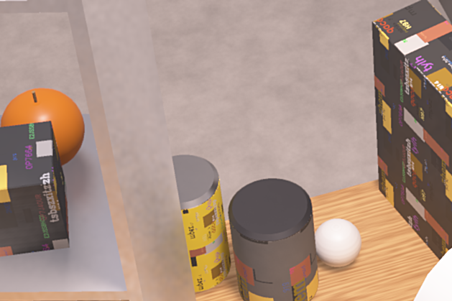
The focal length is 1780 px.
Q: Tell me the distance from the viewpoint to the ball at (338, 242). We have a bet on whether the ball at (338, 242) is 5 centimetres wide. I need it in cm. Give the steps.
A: Real size ≈ 4.1 cm
Opposite edges: (315, 244), (360, 240)
Size in pixels = √((360 - 315)² + (244 - 240)²) = 45 px
Depth = focal length · real size / size in pixels = 1780 · 4.1 / 45 = 162.2 cm
